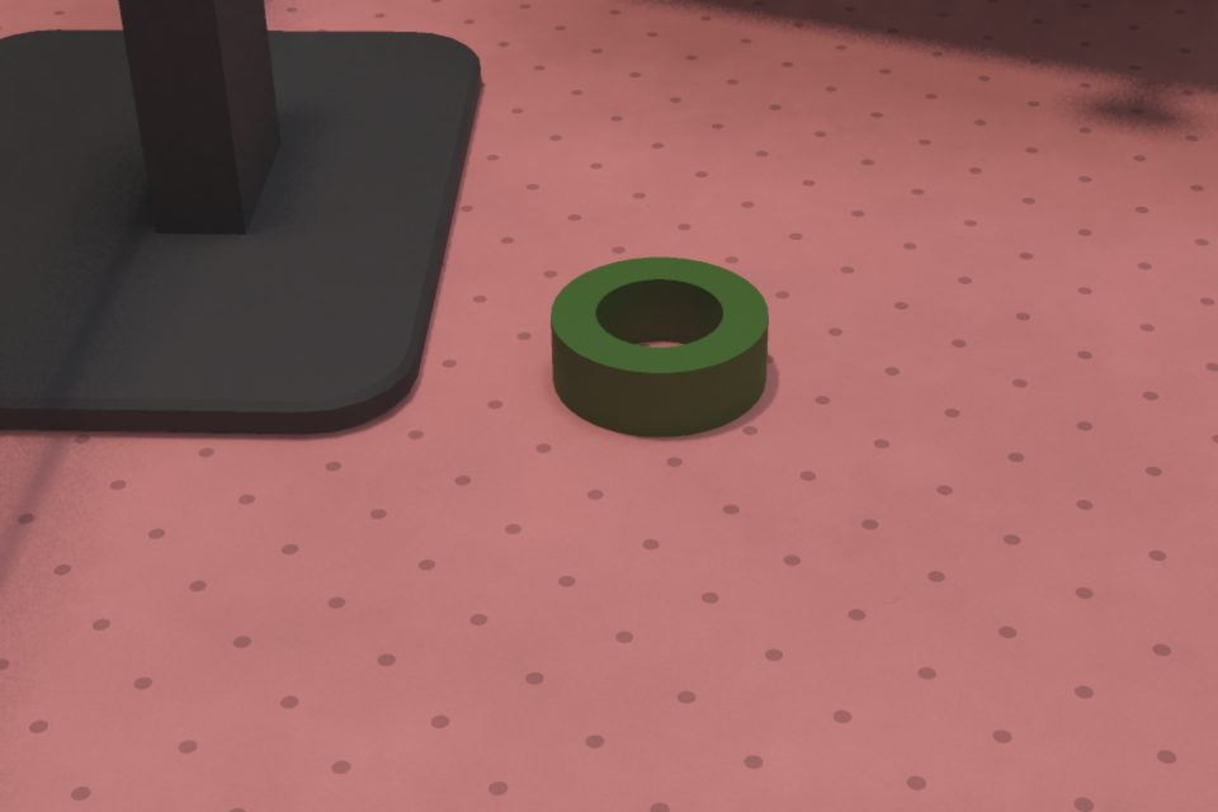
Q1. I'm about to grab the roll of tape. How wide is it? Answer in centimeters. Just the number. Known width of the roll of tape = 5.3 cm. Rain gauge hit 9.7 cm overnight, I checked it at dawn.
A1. 5.3

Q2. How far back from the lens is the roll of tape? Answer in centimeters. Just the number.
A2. 48.2

